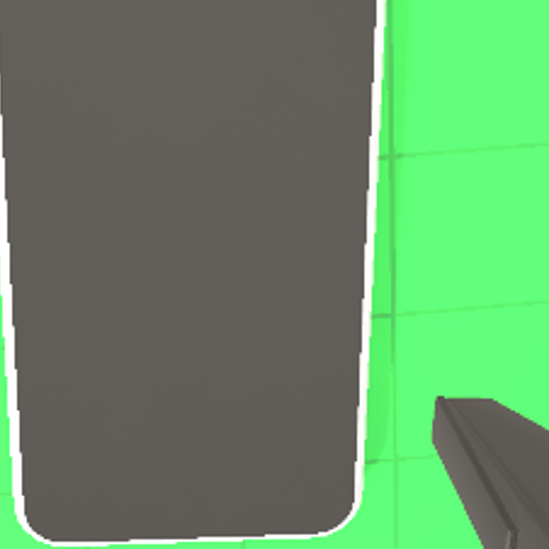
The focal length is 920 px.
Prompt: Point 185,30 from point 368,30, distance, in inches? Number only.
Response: 1.3

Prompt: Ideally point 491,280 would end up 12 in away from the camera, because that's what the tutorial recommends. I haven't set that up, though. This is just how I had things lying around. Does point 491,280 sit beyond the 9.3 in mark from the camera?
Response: no

